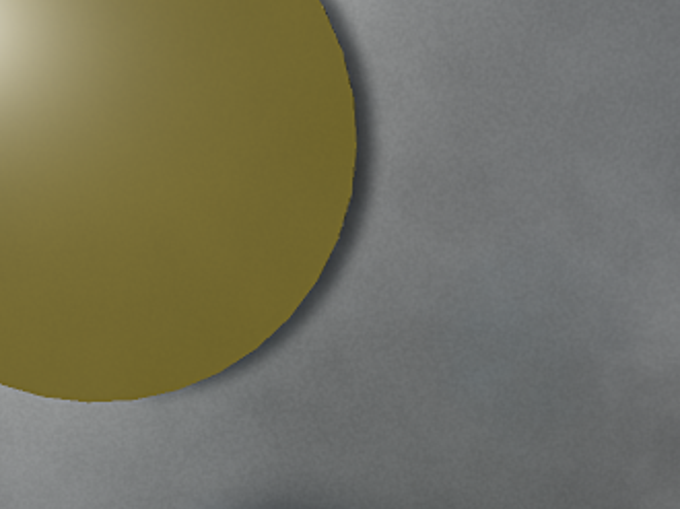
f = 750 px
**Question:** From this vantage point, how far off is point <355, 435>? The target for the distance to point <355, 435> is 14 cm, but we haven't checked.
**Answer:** 13.6 cm.

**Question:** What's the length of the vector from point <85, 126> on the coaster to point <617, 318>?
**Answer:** 9.6 cm.

